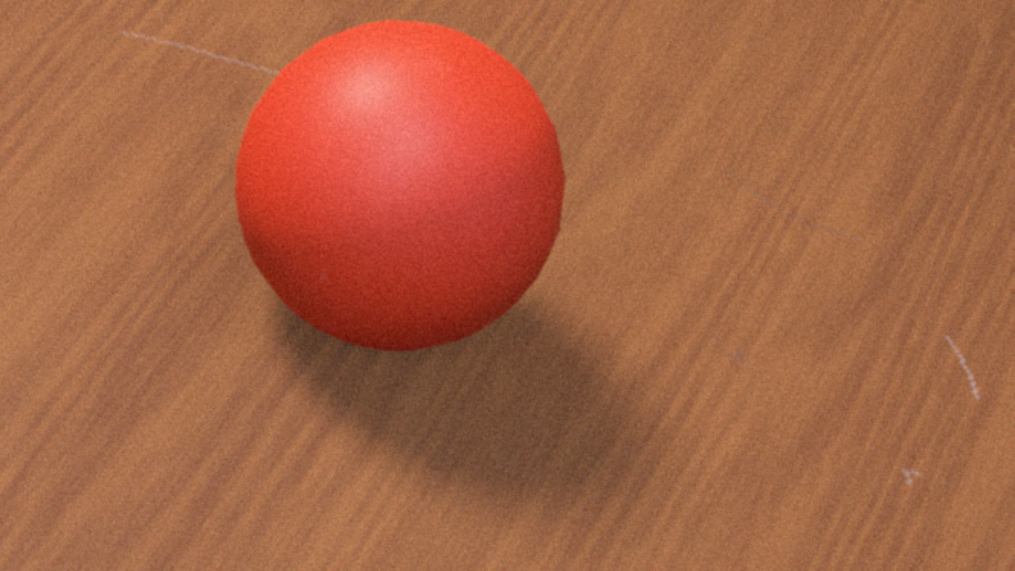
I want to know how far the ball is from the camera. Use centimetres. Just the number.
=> 47.7
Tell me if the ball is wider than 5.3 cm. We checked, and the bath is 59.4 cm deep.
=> no
